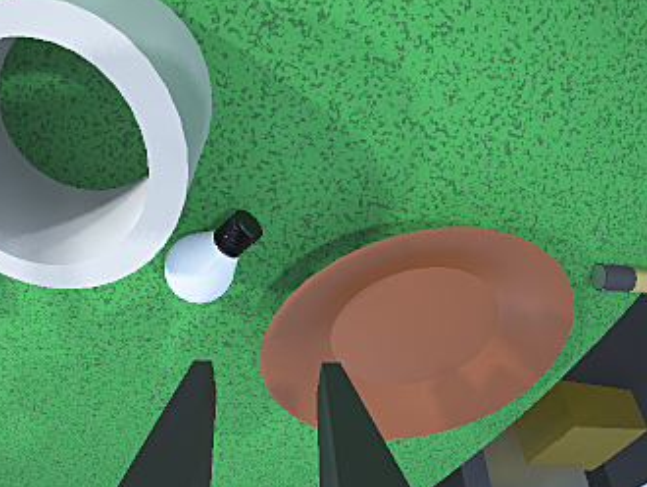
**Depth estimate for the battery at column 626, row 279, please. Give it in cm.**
20

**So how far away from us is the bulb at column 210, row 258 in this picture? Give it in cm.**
16.4

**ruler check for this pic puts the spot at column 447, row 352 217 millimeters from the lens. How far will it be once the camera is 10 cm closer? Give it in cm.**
11.7

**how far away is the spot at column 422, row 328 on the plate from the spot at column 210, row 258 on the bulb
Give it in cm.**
10.8

